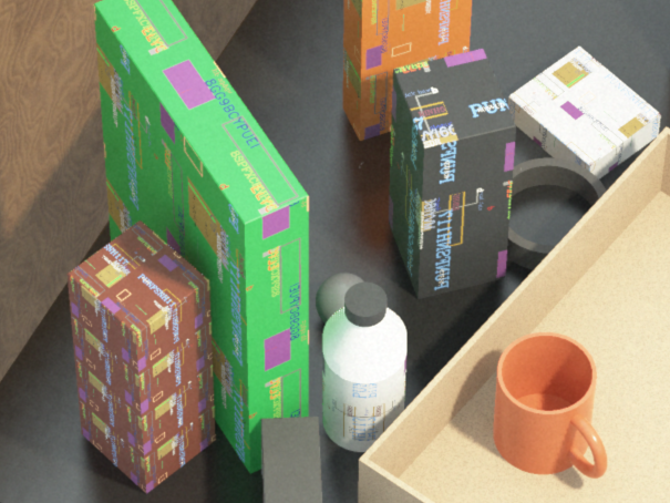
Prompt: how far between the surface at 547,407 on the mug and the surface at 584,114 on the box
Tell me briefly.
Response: That's roughly 0.9 feet.

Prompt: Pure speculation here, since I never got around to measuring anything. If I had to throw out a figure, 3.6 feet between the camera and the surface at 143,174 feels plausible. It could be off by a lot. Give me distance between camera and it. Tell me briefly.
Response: The depth is 8.5 feet.

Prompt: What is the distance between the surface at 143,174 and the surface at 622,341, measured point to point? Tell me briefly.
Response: Around 1.3 feet.

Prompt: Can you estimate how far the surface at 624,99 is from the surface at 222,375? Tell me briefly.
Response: It comes to 1.4 feet.

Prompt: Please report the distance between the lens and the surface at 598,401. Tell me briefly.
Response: Roughly 8.8 feet from the viewpoint.

